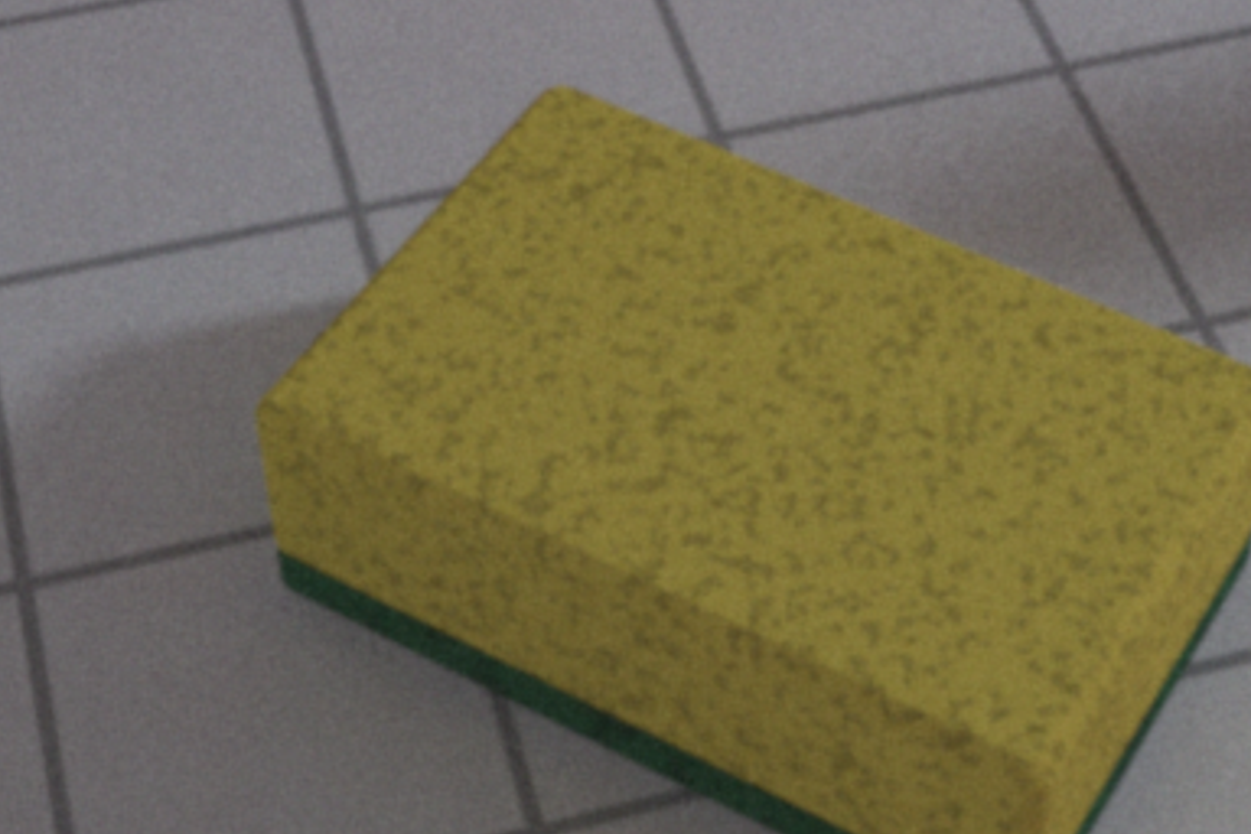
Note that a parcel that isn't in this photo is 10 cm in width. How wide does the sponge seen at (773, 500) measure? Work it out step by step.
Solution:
Depth ≈ 32.7 cm
Edge pixels: (619, 751), (884, 217)
Span in the image = √((884 - 619)² + (751 - 217)²) = 596 px
Focal length ≈ 3020 px
Physical span = depth · span in the image / focal length = 32.7 · 596 / 3020 = 6.5 cm
